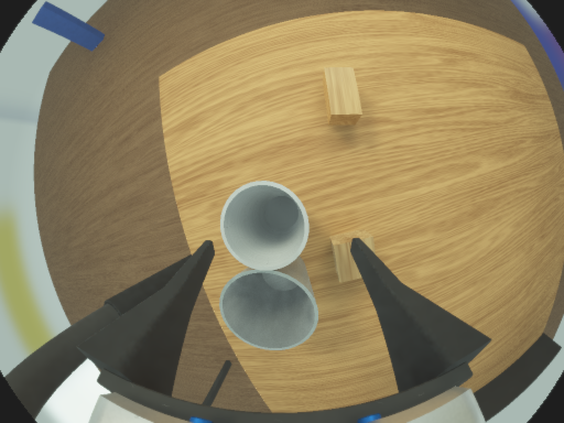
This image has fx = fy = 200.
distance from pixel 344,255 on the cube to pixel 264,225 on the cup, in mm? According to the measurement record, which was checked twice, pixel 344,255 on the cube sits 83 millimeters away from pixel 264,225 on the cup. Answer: 83 millimeters
